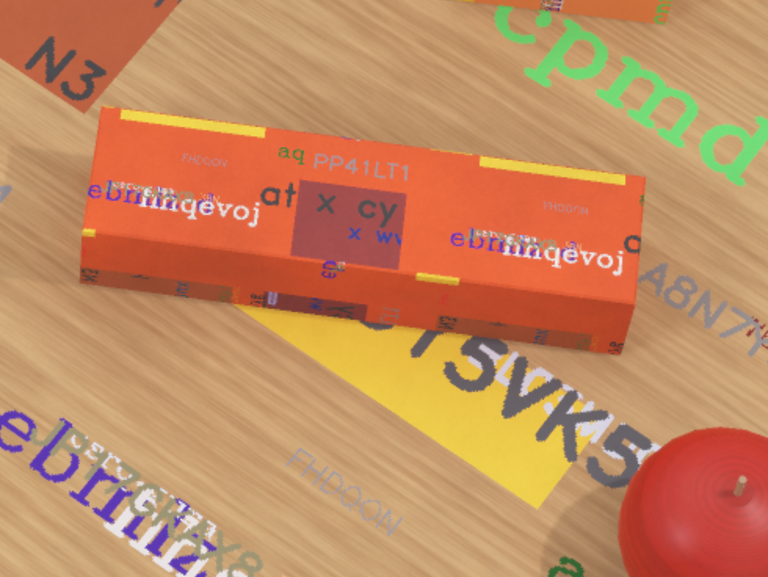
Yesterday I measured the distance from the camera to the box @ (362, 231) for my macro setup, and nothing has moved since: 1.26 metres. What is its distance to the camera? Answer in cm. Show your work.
Distance ≈ 126.0 cm (from the question)
There's nothing to calculate: the depth is 126.0 cm.
